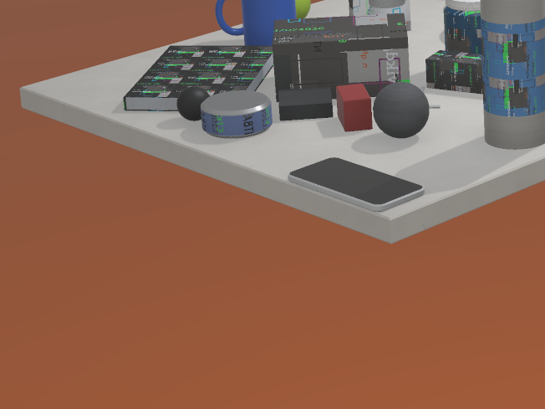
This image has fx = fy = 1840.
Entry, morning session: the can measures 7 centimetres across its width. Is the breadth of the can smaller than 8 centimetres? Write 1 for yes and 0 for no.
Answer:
1
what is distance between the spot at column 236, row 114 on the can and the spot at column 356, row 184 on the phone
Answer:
20 centimetres
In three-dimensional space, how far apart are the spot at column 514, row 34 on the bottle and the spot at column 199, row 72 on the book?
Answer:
It comes to 43 centimetres.
